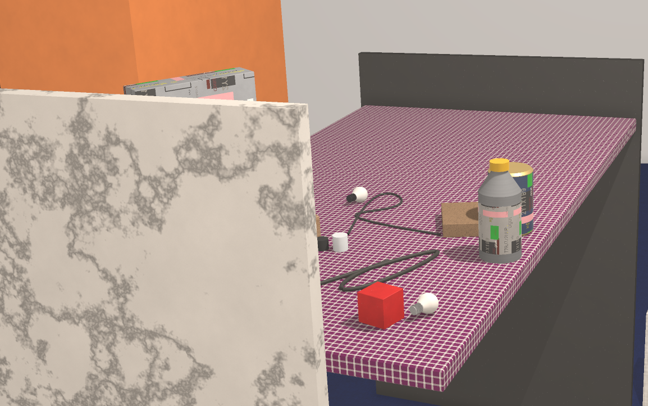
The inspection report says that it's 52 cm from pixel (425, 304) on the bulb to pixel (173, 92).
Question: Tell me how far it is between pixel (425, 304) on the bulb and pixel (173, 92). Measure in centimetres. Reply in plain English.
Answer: According to the information above, 52 centimetres.

